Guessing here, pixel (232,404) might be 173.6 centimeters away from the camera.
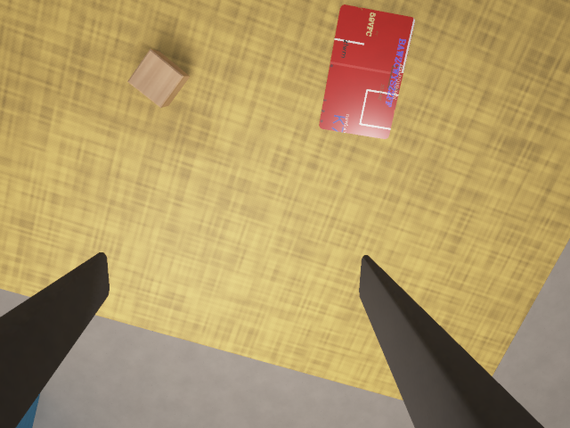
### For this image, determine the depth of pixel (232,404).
Approximately 146.2 centimeters

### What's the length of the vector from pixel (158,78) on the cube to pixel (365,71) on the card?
Approximately 14.5 centimeters

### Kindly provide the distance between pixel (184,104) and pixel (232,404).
Approximately 135.5 centimeters

